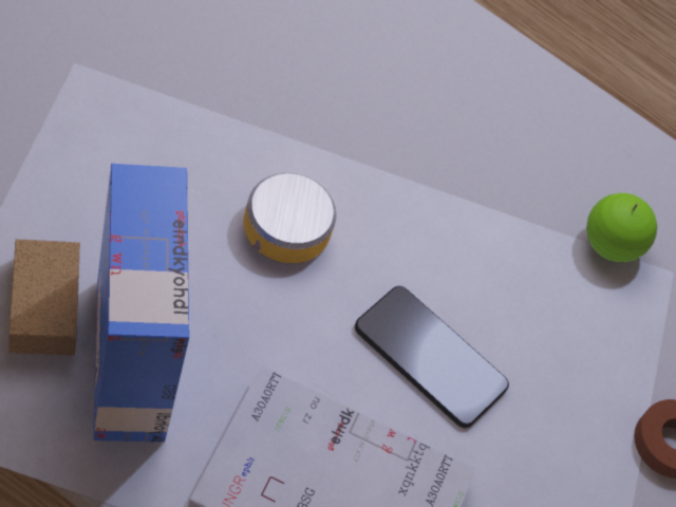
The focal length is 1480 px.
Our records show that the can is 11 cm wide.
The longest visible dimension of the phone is 19 cm.
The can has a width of 11 cm.
